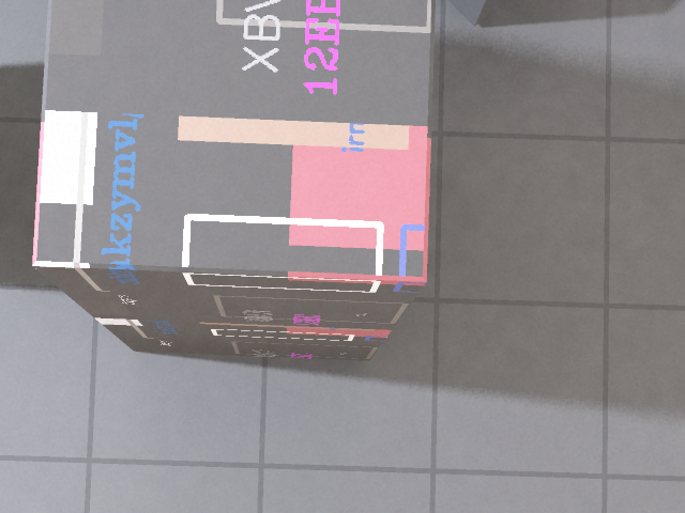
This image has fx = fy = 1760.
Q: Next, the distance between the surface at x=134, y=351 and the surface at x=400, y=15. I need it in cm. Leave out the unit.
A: 22.5
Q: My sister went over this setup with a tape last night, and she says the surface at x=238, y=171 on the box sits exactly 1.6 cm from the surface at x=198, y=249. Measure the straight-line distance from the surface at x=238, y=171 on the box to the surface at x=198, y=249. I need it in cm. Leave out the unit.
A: 1.6
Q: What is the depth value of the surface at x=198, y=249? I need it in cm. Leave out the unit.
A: 31.8
